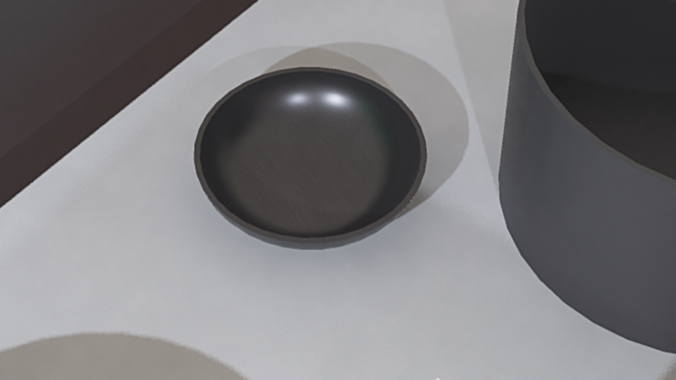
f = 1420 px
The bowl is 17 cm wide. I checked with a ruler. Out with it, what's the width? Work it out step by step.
Actual size = 17.0 cm (your figure)
There's nothing to calculate: the width is 17.0 cm.
